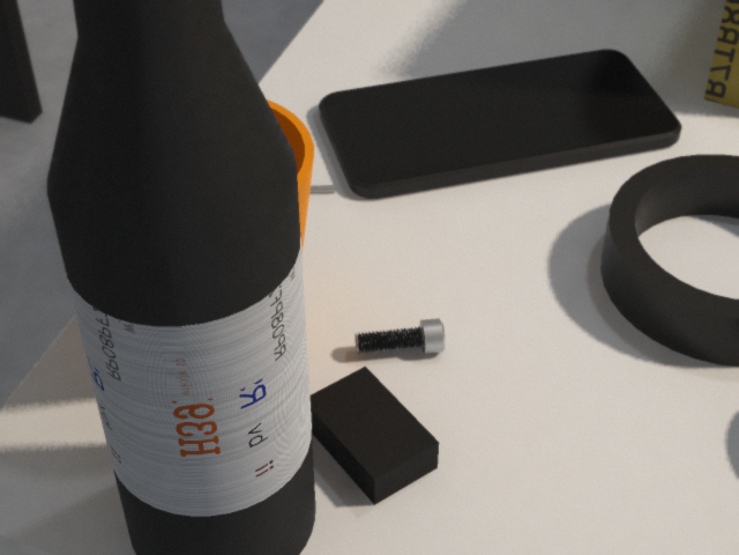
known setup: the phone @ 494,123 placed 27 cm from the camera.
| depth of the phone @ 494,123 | 27 cm. |
